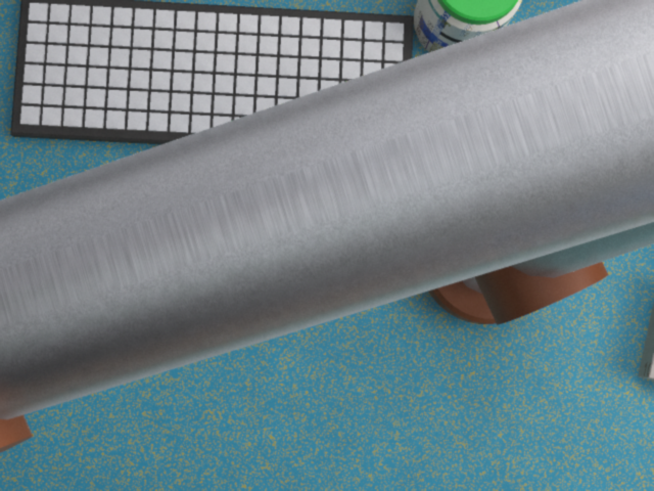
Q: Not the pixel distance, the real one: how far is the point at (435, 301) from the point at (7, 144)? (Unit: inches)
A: 16.2 in
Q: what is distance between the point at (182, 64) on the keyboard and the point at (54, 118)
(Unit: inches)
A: 4.9 in
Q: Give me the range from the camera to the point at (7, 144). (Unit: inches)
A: 36 in
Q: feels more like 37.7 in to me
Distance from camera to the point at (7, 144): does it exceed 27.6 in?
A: yes
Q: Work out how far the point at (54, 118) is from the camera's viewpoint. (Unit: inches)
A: 35.5 in
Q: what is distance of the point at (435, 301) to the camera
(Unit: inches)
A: 35.8 in
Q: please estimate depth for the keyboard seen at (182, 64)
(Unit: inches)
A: 35.8 in
